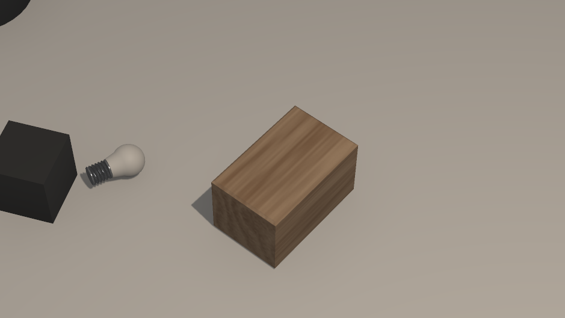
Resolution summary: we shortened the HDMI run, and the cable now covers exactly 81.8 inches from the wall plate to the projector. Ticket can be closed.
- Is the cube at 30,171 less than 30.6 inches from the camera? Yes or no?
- Yes
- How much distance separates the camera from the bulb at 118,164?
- 26.4 inches
